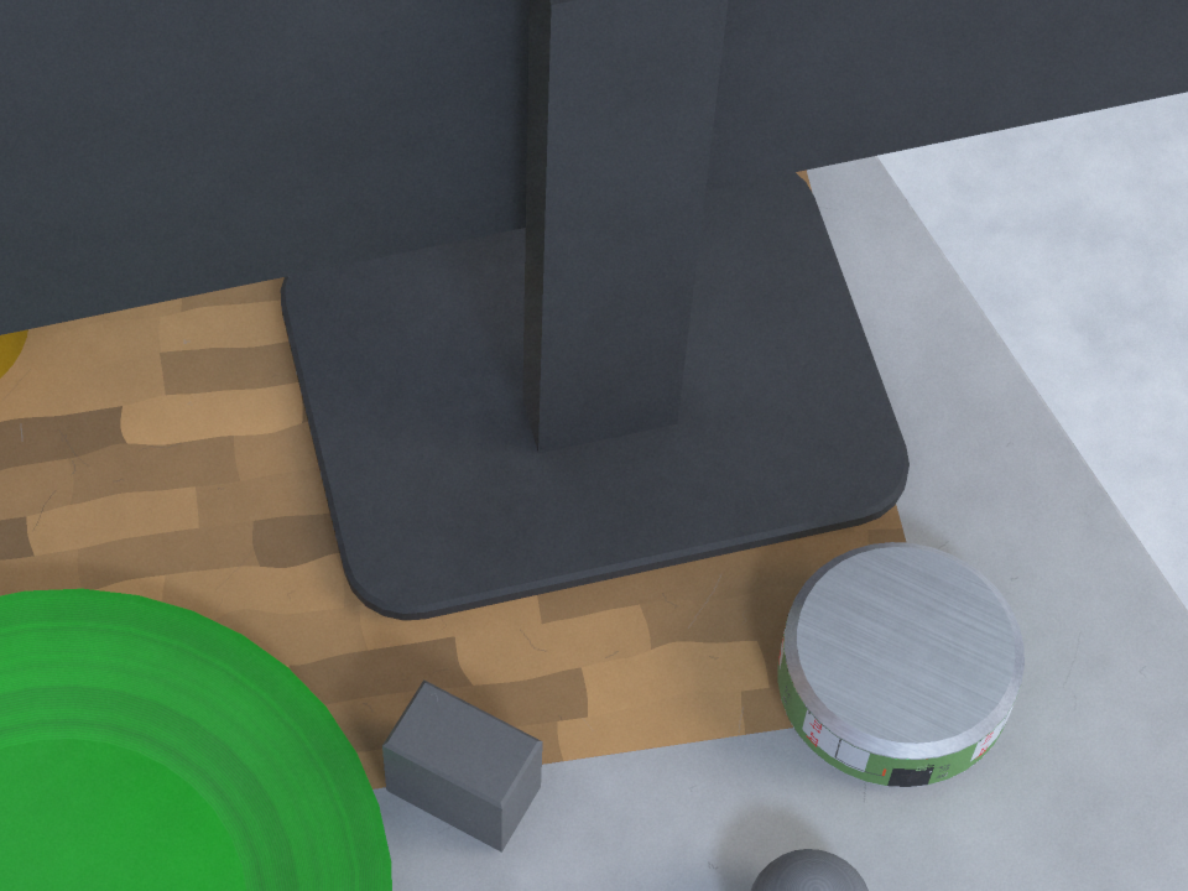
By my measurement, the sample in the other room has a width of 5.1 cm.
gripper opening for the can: 8.4 cm.
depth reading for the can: 93.8 cm.
